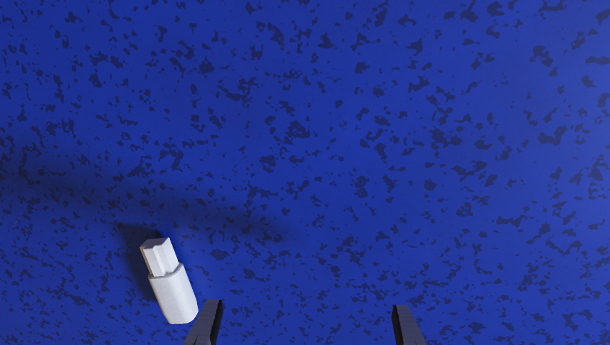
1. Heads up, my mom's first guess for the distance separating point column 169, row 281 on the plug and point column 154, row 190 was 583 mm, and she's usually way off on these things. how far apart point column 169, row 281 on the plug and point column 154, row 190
~42 mm
